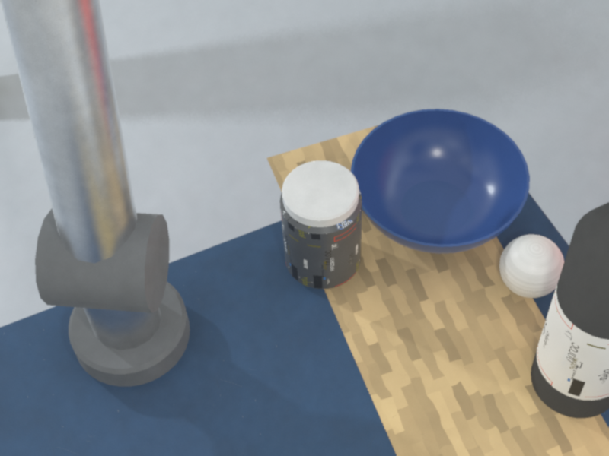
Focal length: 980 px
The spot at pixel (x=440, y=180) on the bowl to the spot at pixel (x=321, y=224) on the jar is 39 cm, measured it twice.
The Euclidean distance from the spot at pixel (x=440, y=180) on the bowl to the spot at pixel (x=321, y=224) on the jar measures 39 cm.
